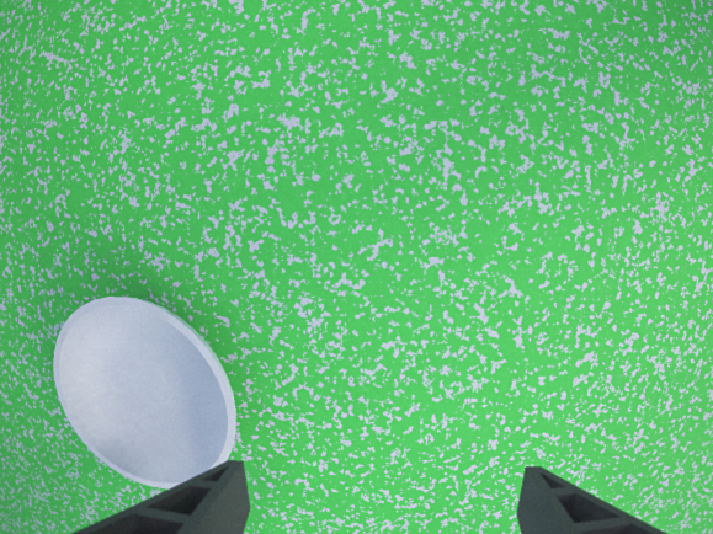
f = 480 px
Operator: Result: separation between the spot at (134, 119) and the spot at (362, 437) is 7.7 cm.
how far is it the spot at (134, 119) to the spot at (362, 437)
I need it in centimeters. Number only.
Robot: 7.7
